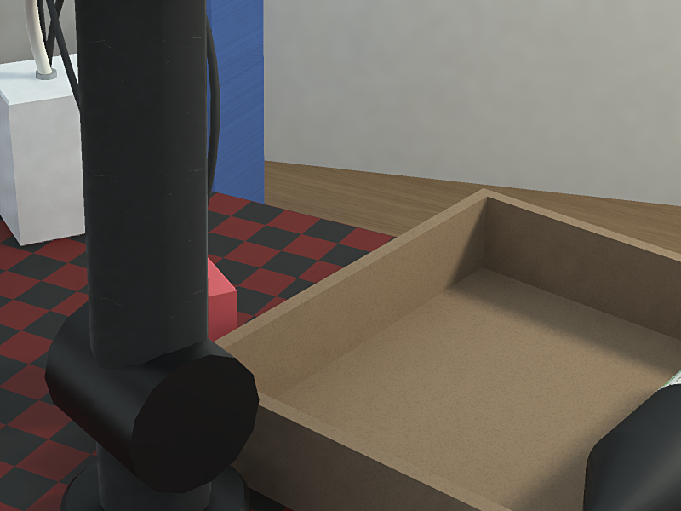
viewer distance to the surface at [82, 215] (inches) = 56.2
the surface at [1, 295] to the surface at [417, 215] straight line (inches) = 86.3
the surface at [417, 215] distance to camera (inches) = 136.5
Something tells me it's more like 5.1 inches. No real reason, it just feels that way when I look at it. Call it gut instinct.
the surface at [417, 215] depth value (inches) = 136.5
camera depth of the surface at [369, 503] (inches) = 39.9
